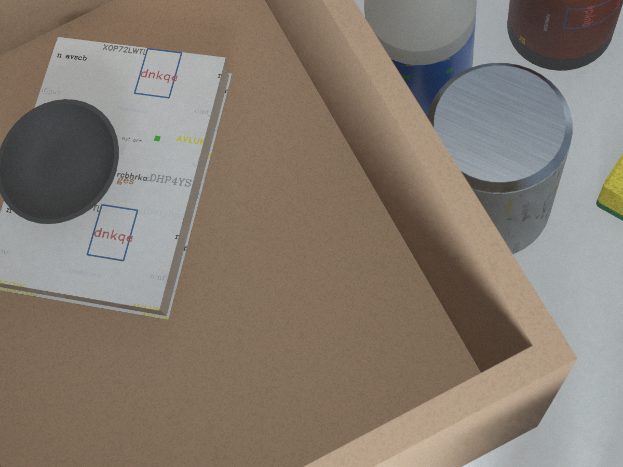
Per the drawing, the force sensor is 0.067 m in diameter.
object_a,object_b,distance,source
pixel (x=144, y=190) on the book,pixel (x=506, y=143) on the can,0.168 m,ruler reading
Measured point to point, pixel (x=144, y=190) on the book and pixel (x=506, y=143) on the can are 0.168 m apart.
